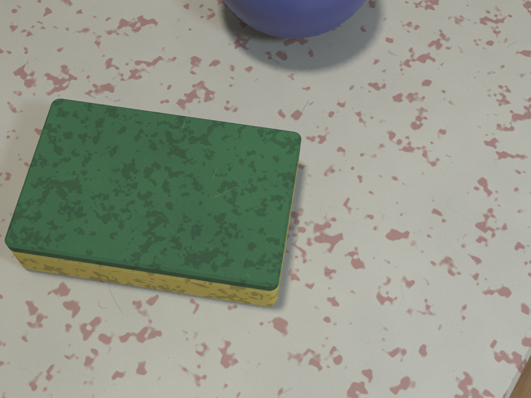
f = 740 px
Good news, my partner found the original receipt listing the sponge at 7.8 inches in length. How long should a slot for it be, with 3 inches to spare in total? 10.8 inches
